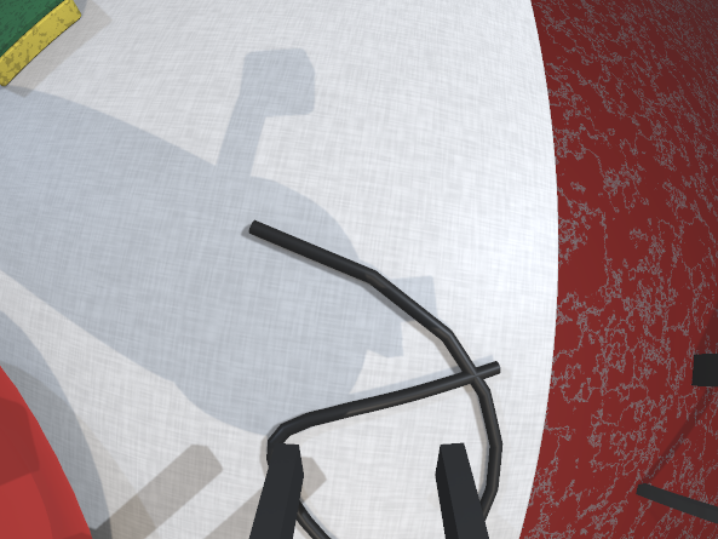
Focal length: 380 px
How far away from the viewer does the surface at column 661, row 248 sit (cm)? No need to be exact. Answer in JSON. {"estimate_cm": 115}
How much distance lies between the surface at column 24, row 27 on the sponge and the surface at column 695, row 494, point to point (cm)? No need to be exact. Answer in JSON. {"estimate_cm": 226}
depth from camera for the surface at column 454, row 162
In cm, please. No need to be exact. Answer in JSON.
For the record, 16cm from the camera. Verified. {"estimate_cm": 16}
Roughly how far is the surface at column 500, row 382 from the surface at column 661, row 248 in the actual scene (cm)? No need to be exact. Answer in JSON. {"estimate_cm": 154}
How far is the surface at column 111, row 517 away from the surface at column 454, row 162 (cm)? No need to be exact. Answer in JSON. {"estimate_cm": 22}
